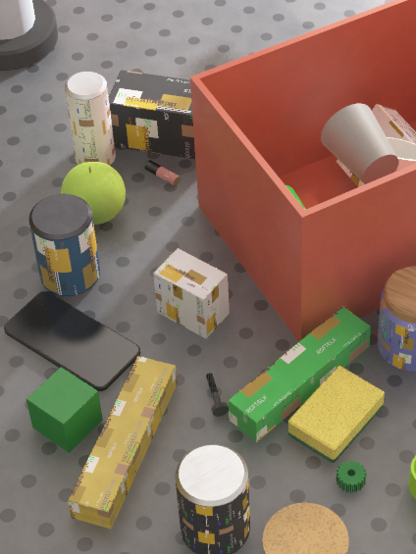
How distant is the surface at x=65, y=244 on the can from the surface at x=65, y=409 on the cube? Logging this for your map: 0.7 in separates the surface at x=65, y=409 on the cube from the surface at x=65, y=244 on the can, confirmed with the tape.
That 0.7 in doesn't fit this picture. I'd estimate 0.7 feet.
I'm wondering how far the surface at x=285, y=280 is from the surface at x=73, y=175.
1.1 feet
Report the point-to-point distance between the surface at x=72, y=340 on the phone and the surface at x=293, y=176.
1.2 feet
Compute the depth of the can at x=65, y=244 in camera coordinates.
5.6 feet
